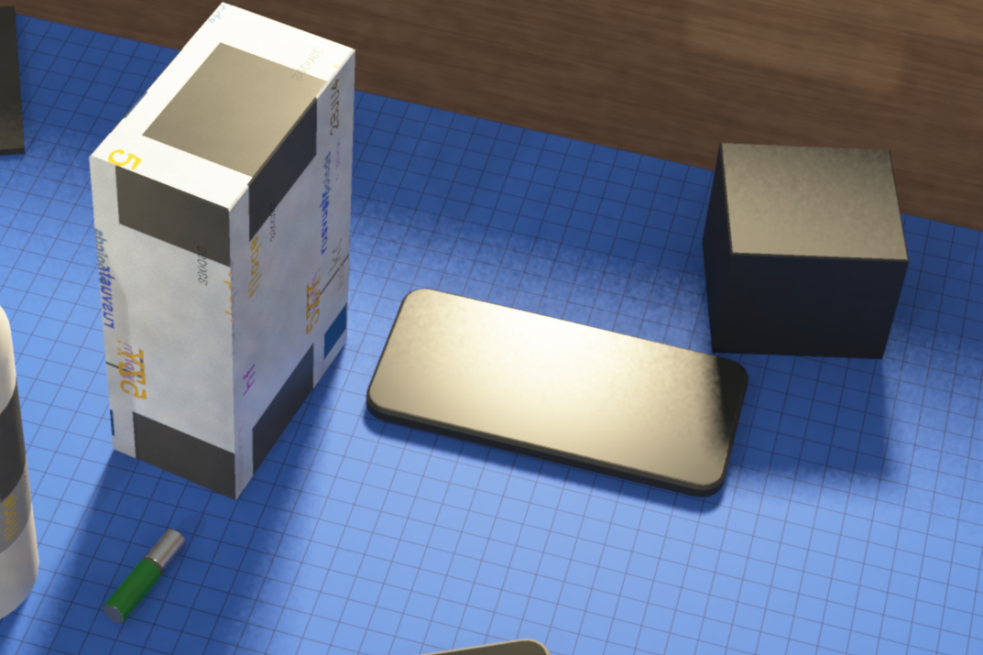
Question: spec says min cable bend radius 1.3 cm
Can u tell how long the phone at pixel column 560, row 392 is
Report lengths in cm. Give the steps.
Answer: Distance from the camera ≈ 103.4 cm
Opposite edges: (383, 348), (735, 433)
Apparent size = √((735 - 383)² + (433 - 348)²) = 362 px
Focal length ≈ 2400 px
Actual size = distance from the camera × apparent size / focal length = 103.4 × 362 / 2400 = 15.6 cm
